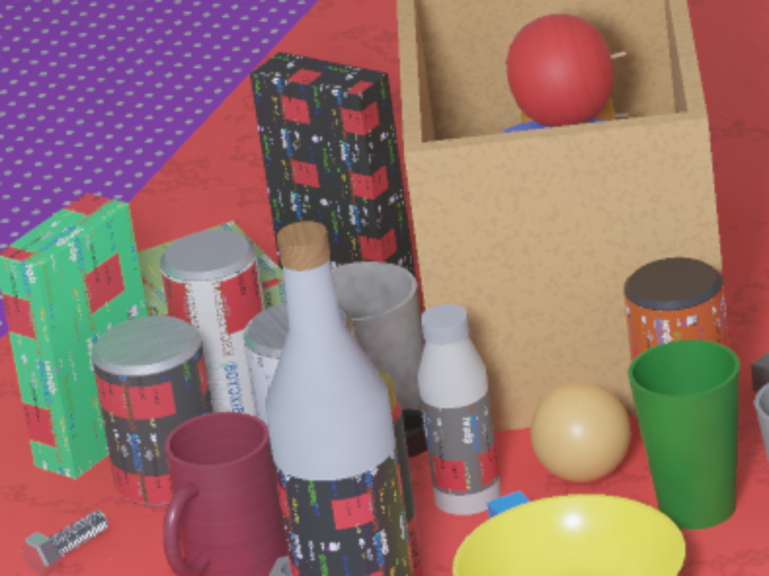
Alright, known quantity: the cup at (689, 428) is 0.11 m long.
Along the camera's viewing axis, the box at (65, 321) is 2.65 m out.
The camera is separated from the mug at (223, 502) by 2.54 m.
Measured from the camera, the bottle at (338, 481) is 2.4 m away.
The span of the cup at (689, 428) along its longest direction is 0.11 m.
